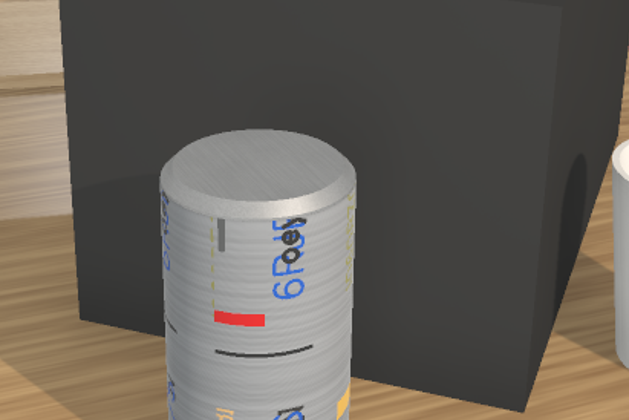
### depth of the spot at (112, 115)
20.1 inches

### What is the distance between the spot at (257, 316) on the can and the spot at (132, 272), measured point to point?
5.7 inches

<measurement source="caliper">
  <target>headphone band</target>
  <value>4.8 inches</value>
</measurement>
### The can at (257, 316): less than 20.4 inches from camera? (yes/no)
yes

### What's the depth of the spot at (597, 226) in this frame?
25.5 inches

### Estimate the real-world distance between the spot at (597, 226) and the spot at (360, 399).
7.9 inches

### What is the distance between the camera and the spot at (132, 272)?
21.3 inches

